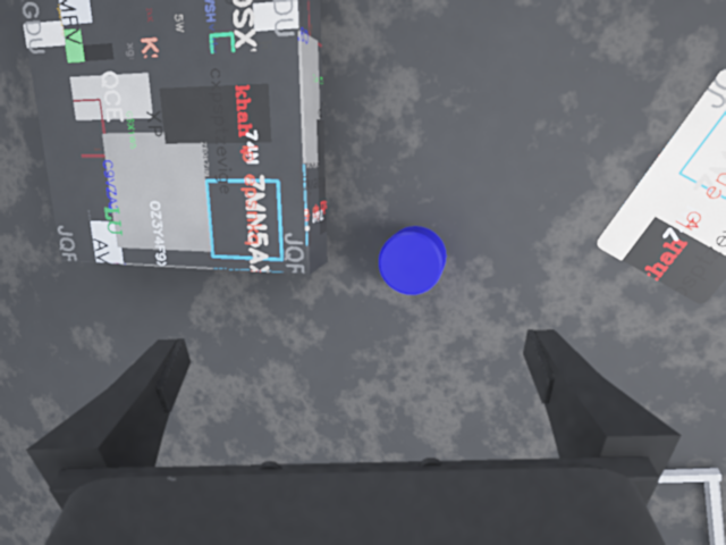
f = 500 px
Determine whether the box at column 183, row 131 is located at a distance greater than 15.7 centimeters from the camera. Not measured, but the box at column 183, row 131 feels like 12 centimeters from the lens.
yep
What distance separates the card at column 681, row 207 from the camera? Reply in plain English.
Somewhere near 21.9 centimeters.
